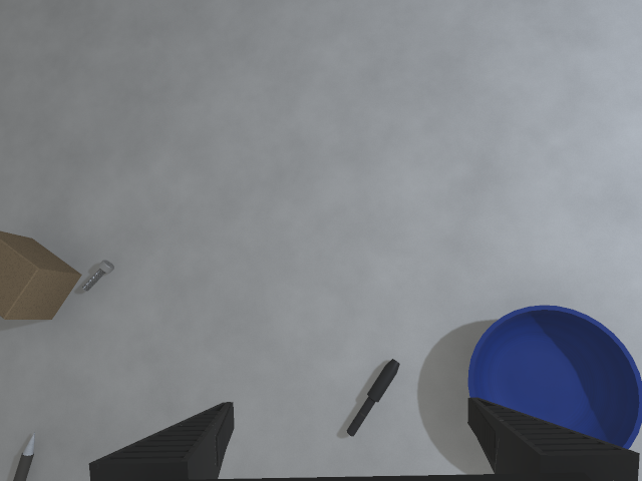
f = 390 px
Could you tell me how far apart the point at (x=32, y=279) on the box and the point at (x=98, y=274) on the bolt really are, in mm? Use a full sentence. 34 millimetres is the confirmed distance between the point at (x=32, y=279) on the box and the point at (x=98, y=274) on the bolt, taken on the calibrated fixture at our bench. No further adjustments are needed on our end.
The segment joining the point at (x=32, y=279) on the box and the point at (x=98, y=274) on the bolt has a length of 34 millimetres.
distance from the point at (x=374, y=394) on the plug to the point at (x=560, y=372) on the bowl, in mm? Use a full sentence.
Going straight from the point at (x=374, y=394) on the plug to the point at (x=560, y=372) on the bowl covers 94 millimetres.
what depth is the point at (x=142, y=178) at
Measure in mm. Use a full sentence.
The z-distance from the camera to the point at (x=142, y=178) is 262 millimetres.
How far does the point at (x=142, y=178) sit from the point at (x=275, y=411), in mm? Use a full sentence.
The distance from the point at (x=275, y=411) to the point at (x=142, y=178) is 170 millimetres.
